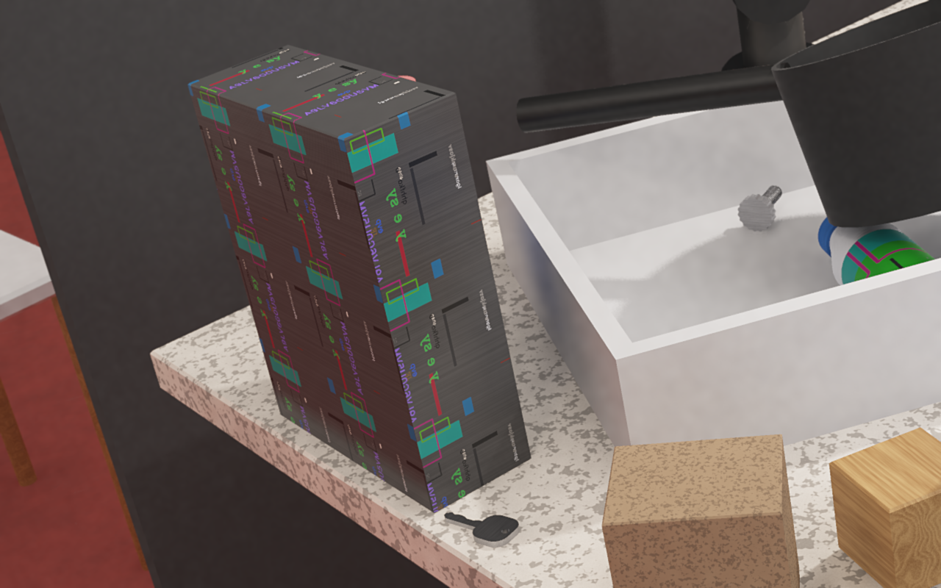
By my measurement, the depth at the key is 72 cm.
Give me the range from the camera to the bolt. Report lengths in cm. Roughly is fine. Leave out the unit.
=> 92
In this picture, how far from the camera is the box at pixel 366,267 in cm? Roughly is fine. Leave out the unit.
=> 70
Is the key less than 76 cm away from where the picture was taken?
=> Yes
